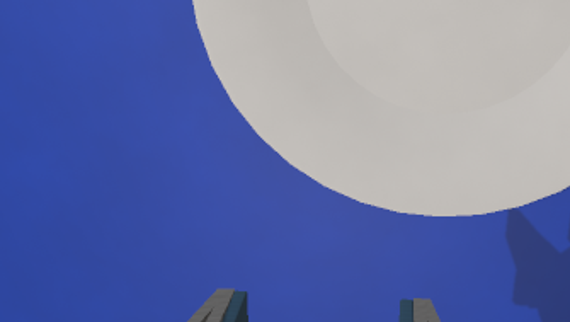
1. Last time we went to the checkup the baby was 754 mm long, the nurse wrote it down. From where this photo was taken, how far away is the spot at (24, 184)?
Roughly 419 mm.
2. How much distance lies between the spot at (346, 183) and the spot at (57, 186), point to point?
Roughly 176 mm.
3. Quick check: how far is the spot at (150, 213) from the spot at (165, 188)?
Roughly 21 mm.
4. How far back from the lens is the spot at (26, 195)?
Roughly 422 mm.
